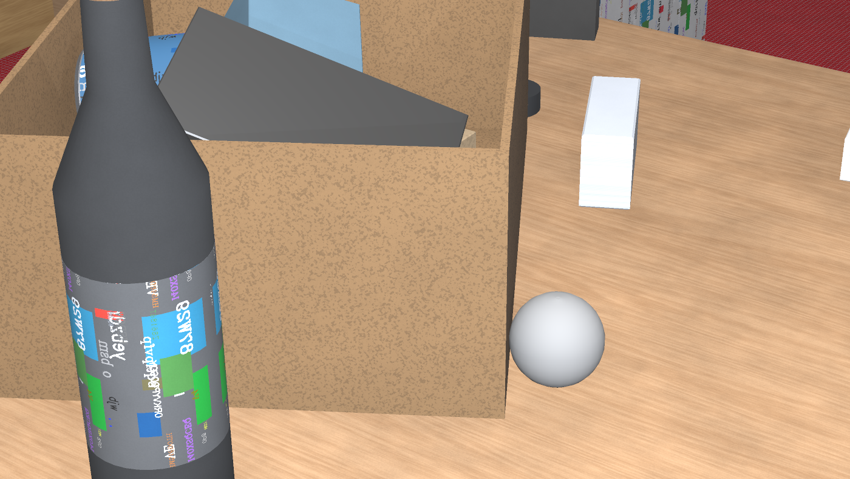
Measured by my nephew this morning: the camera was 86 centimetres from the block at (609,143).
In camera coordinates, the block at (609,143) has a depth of 86 centimetres.
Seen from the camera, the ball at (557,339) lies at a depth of 70 centimetres.
